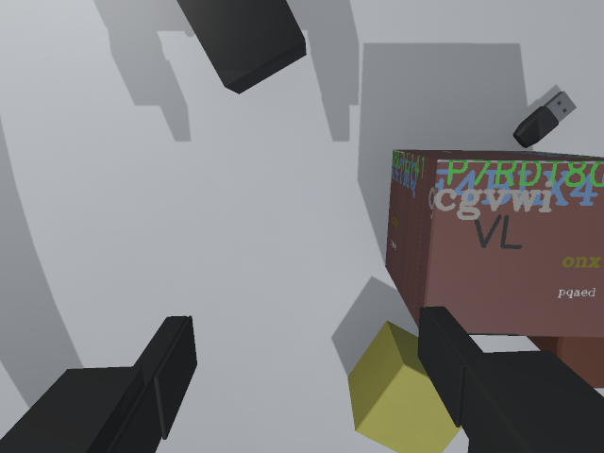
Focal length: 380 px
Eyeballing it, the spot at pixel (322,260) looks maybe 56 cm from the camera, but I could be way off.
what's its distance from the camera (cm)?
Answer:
24.1 cm.
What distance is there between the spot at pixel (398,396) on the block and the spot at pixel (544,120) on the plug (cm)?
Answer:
17.1 cm.
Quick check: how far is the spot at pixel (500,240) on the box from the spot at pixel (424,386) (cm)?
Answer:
9.9 cm.
